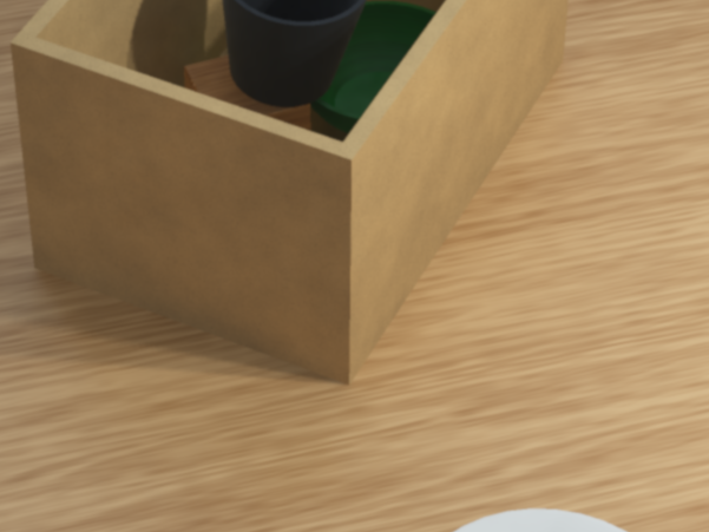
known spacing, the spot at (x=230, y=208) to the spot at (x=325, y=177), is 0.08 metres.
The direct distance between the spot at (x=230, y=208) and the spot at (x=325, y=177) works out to 0.08 metres.
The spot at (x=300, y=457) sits 1.58 metres from the camera.
